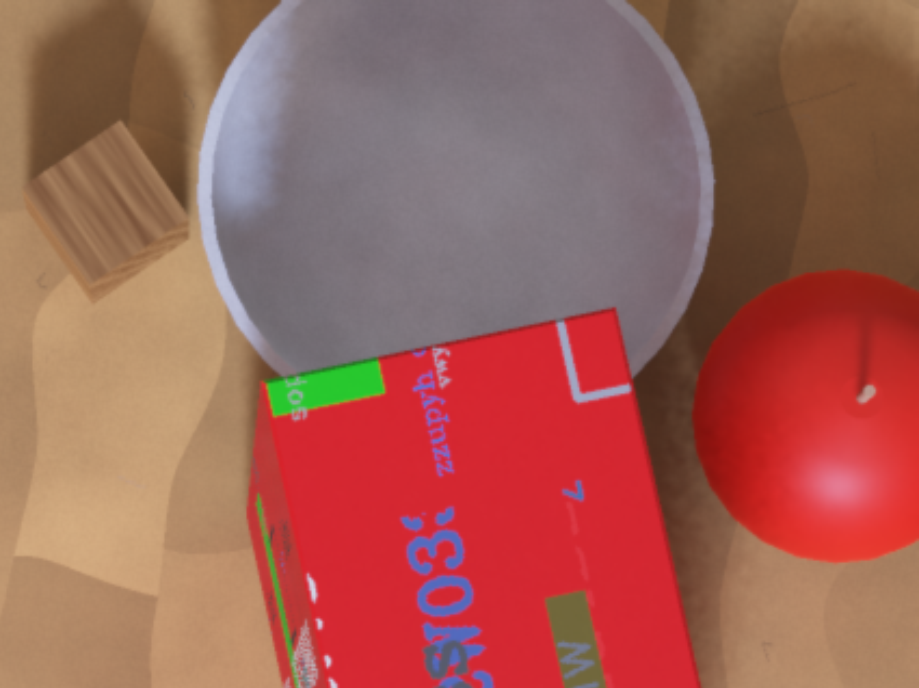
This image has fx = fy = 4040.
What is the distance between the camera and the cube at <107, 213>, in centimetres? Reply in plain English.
Maybe 90.3 centimeters.
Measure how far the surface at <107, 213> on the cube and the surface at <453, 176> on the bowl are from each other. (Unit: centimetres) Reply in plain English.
About 8.3 centimeters.
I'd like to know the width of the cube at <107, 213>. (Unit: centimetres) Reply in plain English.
2.8 centimeters, roughly.
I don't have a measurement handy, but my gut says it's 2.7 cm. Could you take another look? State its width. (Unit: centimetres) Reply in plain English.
2.8 centimeters, roughly.
